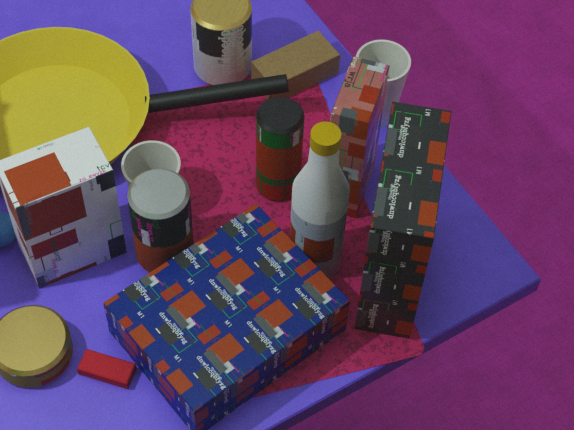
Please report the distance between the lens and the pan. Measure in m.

1.45

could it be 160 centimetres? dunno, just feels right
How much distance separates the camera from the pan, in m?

1.45

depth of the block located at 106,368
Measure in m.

1.23

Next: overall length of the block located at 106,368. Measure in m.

0.06

